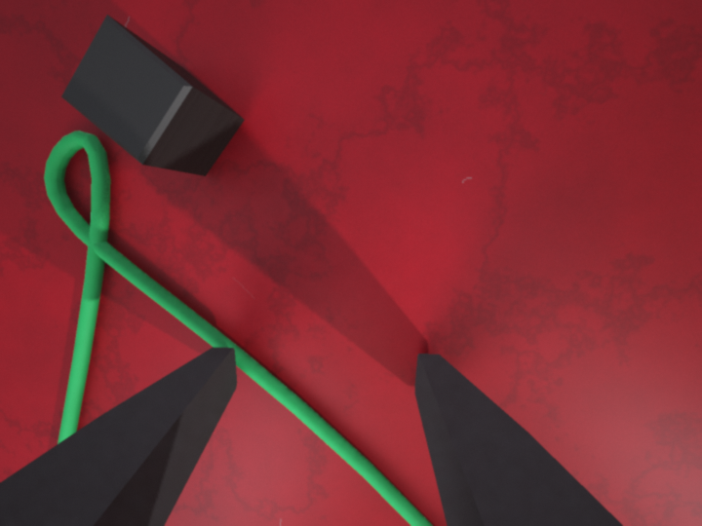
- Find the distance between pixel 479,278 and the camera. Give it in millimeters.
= 123
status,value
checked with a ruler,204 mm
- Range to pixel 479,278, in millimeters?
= 204
